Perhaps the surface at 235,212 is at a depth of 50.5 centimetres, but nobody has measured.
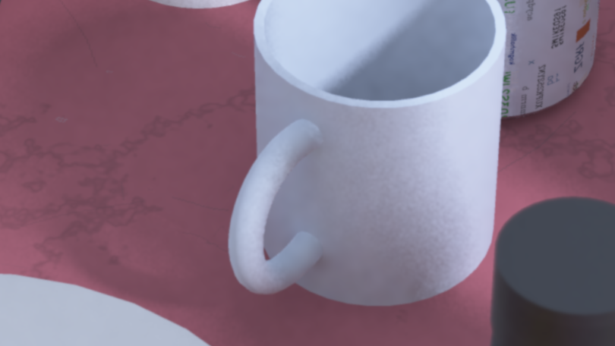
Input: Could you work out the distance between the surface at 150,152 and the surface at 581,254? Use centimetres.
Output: Approximately 38 centimetres
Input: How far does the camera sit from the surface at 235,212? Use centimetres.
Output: Approximately 69.2 centimetres
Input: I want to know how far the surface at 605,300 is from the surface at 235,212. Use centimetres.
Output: Approximately 27.9 centimetres
